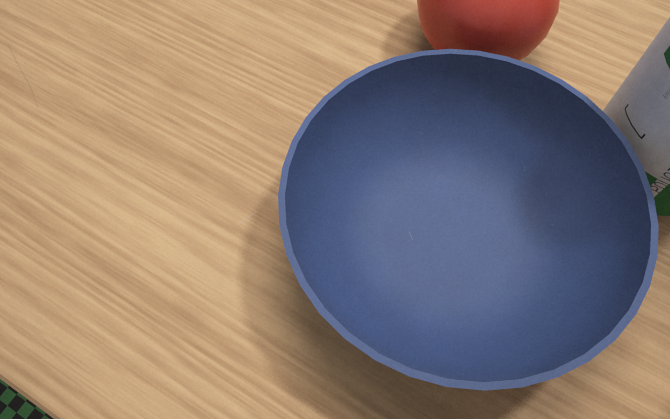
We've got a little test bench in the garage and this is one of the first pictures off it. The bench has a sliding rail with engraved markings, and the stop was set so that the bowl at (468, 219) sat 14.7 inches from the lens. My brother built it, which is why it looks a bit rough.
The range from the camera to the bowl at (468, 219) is 14.7 inches.
